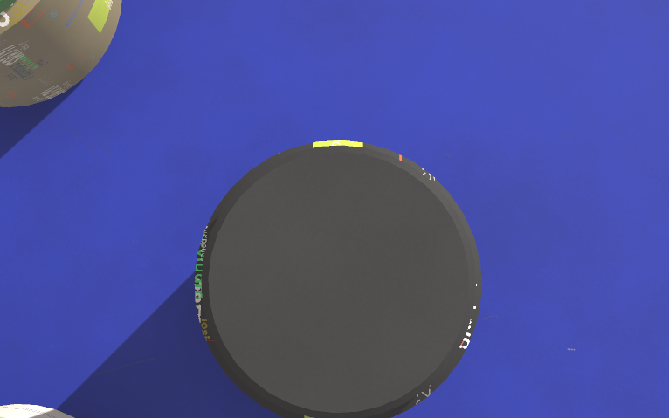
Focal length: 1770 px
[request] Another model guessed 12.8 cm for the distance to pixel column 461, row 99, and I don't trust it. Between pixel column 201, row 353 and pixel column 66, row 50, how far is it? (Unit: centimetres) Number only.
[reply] 12
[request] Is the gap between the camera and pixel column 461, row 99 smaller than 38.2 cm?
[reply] No.
